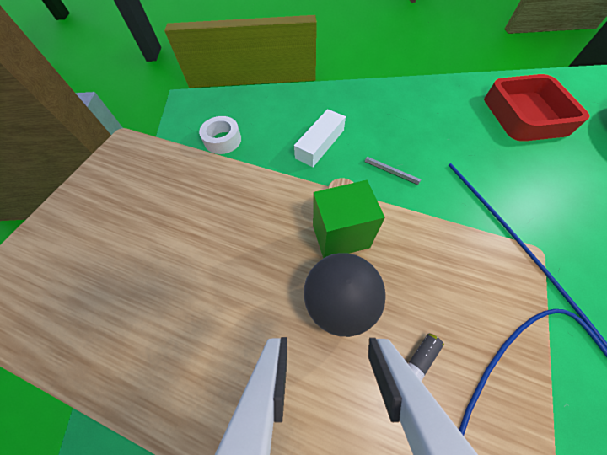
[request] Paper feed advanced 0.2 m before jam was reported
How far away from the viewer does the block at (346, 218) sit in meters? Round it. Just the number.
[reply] 0.22
